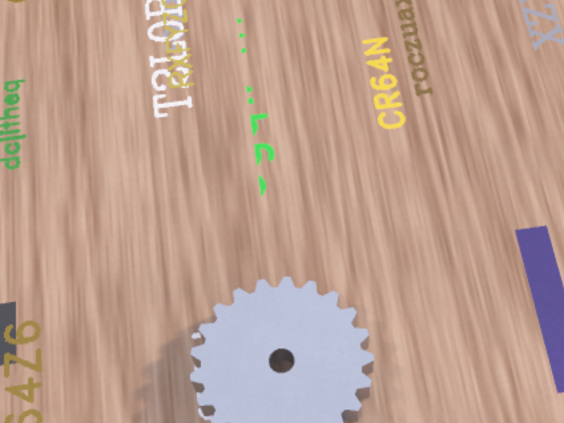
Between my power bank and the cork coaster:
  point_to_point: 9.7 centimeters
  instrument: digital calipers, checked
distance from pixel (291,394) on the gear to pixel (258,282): 3.6 centimeters
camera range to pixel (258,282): 30.4 centimeters
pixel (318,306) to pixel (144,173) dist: 7.8 centimeters
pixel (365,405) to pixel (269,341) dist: 3.4 centimeters
